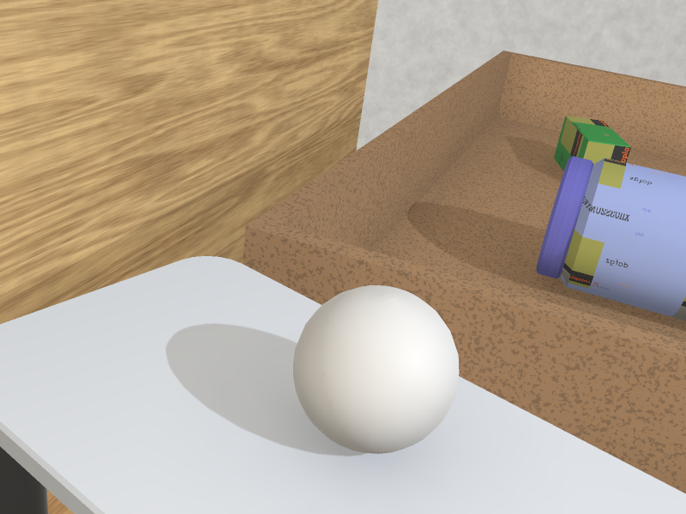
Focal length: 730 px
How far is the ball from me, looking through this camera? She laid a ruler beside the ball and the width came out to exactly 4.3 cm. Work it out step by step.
True size = 4.3 cm (your figure)
Edge pixels: (293, 369), (458, 369)
Apparent size = 458 - 293 = 165 px
Depth = focal length * true size / apparent size = 730 * 4.3 / 165 = 19.0 cm
